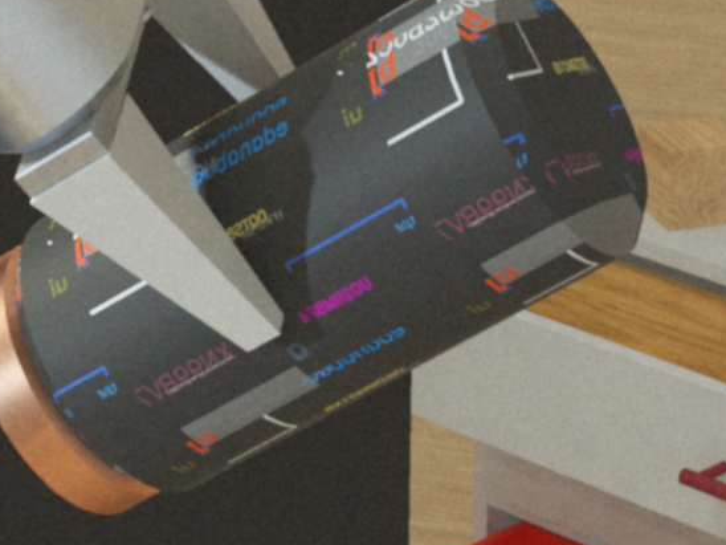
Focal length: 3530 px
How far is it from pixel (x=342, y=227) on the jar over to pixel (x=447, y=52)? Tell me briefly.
Straight line: 43 mm.
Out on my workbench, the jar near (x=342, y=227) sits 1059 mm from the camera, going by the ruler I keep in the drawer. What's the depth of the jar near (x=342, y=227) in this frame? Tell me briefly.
You said it's 1059 mm.
